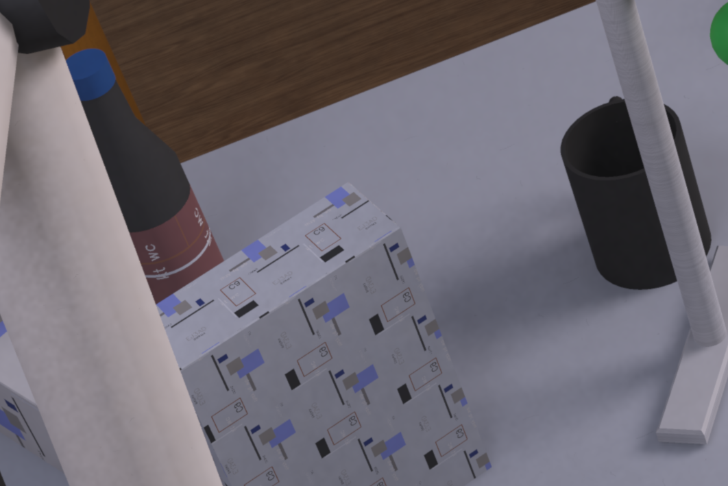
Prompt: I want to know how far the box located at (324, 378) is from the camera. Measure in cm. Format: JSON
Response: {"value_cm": 143.8}

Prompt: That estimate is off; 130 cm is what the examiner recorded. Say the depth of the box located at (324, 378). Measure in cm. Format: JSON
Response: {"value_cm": 130}

